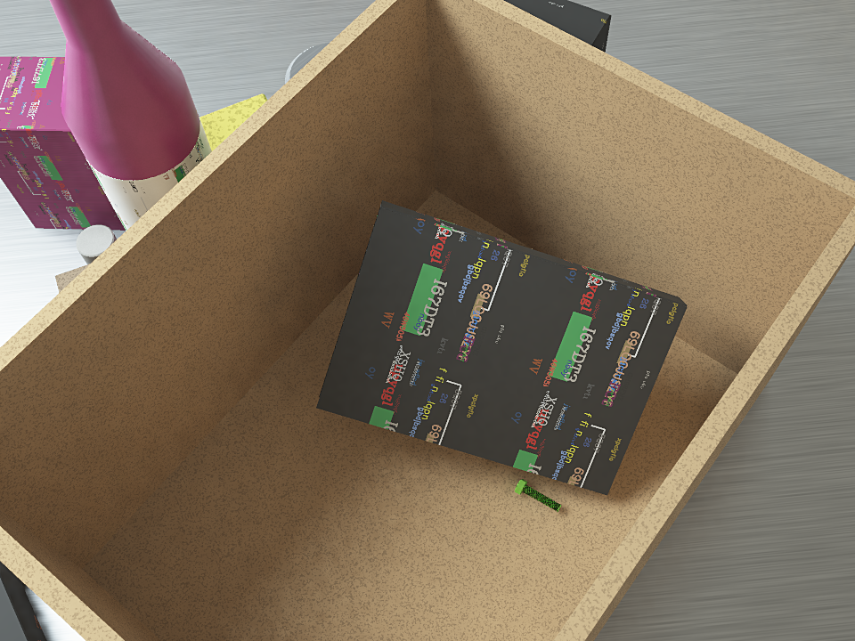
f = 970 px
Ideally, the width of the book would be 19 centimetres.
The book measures 14 centimetres across.
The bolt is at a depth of 64 centimetres.
